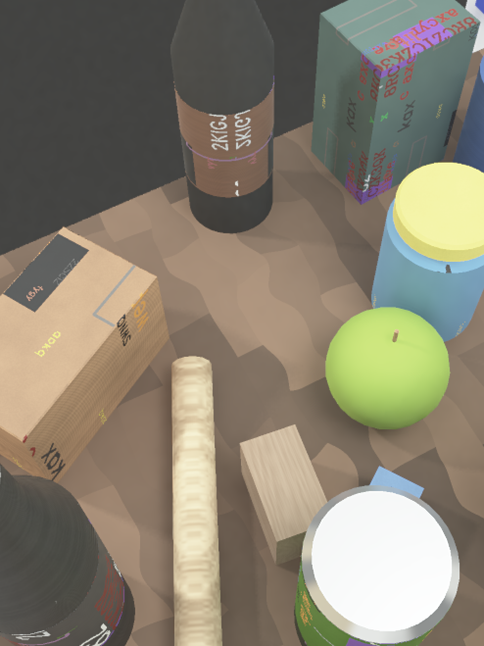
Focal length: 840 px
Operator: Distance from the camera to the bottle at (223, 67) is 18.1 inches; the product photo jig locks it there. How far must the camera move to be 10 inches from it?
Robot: 8.1 inches
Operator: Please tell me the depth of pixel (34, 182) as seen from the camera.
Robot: About 40 inches
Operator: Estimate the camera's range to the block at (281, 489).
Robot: About 17.4 inches
